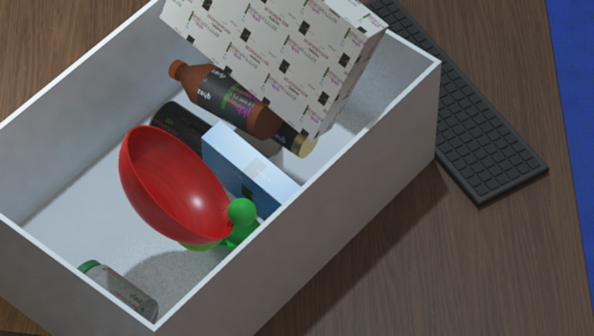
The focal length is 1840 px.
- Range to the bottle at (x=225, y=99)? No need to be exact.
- about 2.6 m
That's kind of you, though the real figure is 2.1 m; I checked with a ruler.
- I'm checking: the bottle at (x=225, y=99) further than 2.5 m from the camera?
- no
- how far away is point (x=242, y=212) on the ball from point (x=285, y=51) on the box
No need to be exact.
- about 0.2 m
